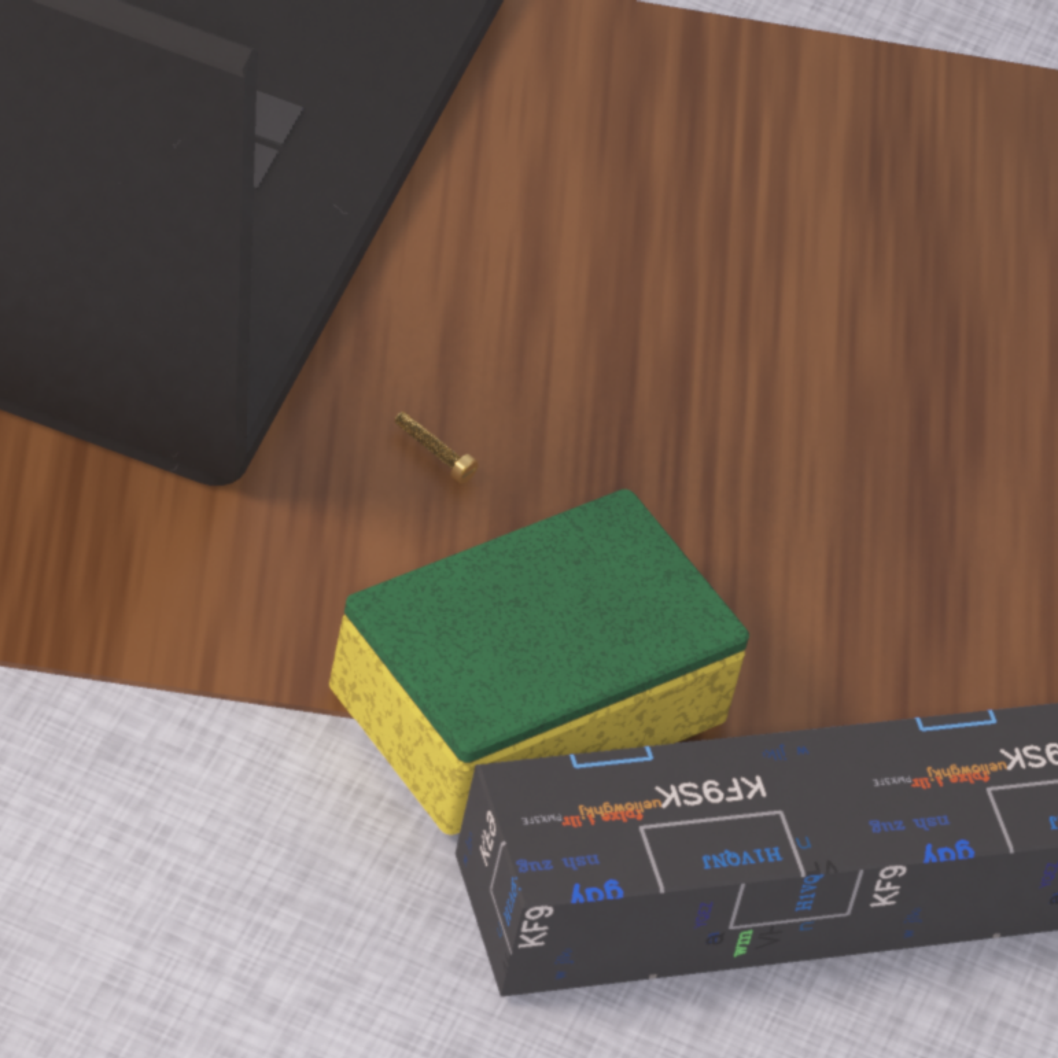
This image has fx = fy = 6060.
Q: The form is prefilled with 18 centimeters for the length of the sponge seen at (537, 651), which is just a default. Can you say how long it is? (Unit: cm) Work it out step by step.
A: Distance ≈ 151.2 cm
Endpoints: (363, 730), (712, 585)
Apparent span = sqrt((712 - 363)^2 + (730 - 585)^2) = 378 px
Actual span = distance * apparent span / focal length = 151.2 * 378 / 6060 = 9.4 cm
